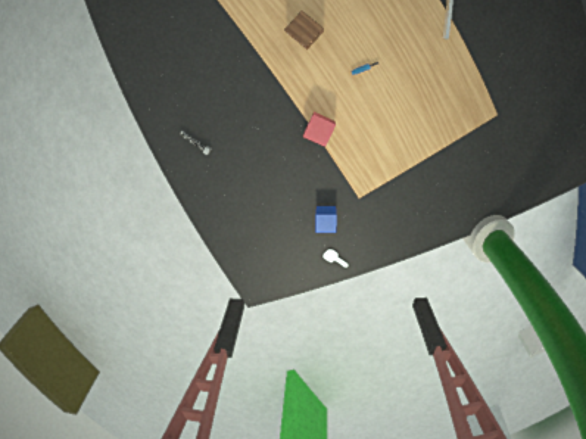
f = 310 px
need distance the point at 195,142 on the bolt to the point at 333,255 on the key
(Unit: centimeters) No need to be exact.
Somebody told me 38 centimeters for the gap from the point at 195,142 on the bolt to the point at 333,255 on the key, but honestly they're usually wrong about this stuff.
Around 29 centimeters.
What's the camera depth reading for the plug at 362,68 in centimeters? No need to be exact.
It's about 37 centimeters away.
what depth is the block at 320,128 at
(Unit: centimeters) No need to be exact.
Looks like 39 centimeters.
